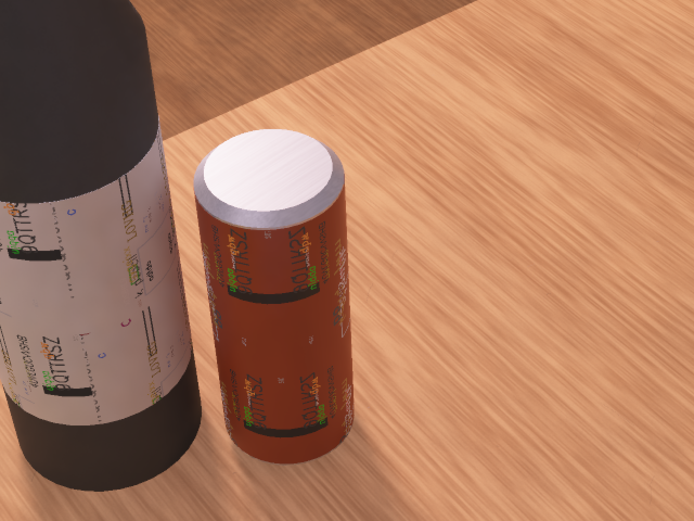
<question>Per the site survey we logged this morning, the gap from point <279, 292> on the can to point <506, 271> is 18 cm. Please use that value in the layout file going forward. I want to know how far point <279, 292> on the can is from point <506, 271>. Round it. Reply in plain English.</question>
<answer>I get 18 cm.</answer>
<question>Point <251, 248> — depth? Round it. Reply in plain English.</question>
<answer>50 cm.</answer>
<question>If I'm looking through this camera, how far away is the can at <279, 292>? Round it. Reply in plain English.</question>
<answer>That's 52 cm.</answer>
